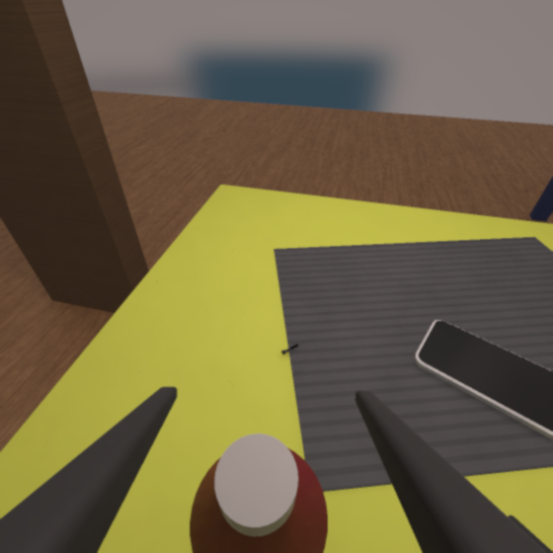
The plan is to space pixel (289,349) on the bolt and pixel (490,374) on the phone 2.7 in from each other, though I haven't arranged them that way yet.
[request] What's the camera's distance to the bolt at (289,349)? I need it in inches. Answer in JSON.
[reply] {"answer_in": 13.4}
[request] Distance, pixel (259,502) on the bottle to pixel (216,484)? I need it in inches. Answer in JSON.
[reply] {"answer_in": 0.6}
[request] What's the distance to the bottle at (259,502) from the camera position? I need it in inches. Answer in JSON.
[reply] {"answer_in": 4.4}
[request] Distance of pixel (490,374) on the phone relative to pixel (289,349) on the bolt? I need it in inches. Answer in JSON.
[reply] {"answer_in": 7.7}
